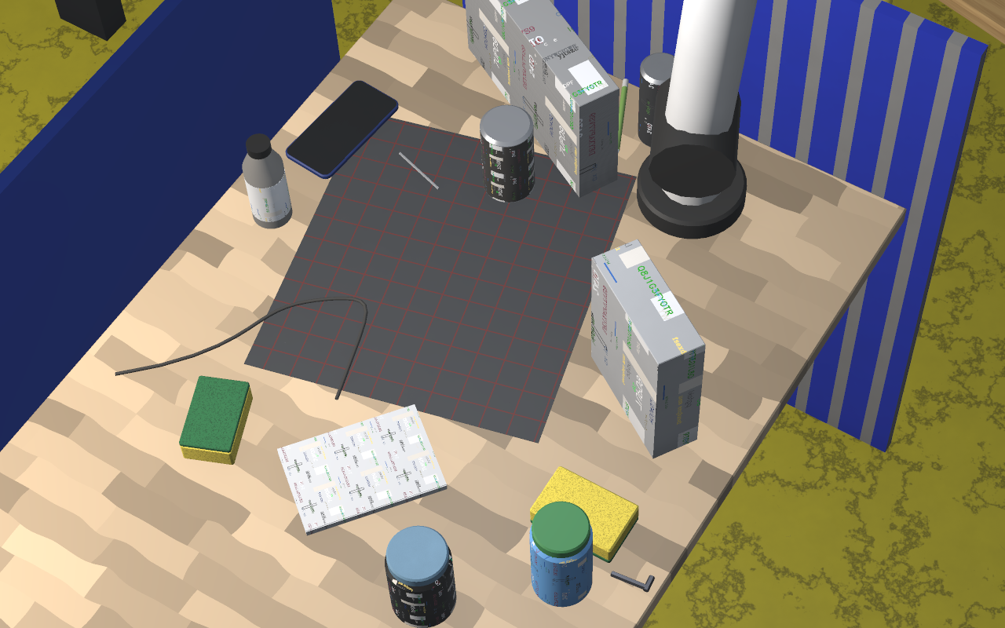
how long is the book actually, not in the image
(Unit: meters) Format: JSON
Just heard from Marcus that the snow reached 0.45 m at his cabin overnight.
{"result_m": 0.17}
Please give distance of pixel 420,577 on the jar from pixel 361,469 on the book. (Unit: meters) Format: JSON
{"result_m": 0.23}
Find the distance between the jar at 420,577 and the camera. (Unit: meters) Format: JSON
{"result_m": 2.21}
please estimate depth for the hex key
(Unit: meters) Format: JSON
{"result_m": 2.32}
